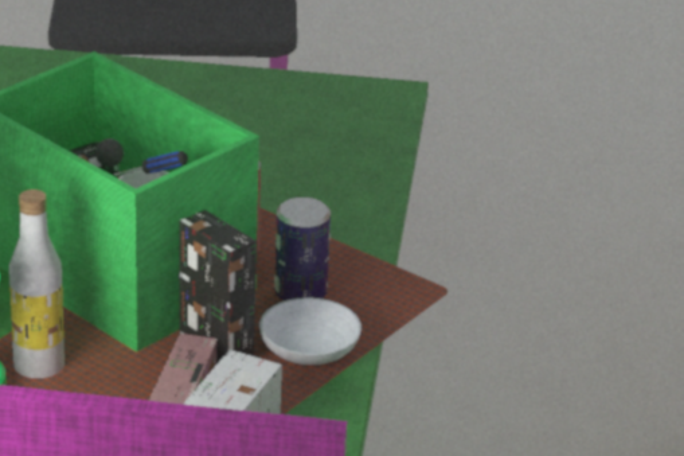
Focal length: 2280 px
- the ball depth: 2.8 metres
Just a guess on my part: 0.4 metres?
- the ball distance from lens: 2.8 metres
